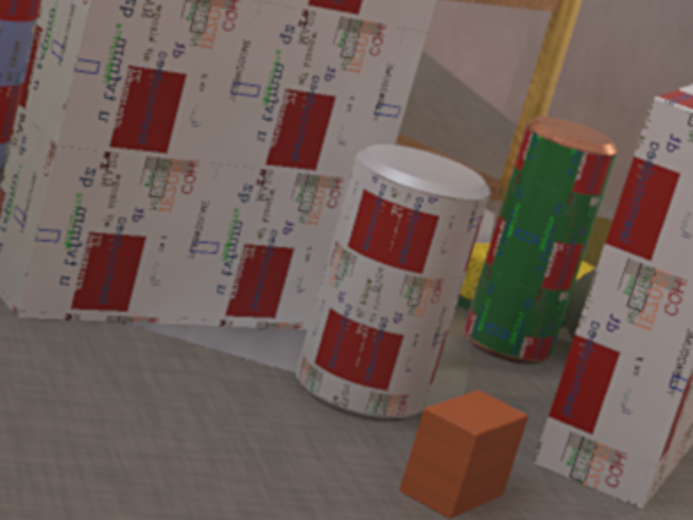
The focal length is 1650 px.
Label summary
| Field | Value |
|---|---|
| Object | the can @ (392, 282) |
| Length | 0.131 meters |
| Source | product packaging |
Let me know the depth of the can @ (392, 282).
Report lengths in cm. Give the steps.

True span = 13.1 cm (from the question)
Endpoints: (350, 415), (429, 153)
Apparent span = sqrt((429 - 350)**2 + (415 - 153)**2) = 274 px
Depth = focal length * true span / apparent span = 1650 * 13.1 / 274 = 78.9 cm
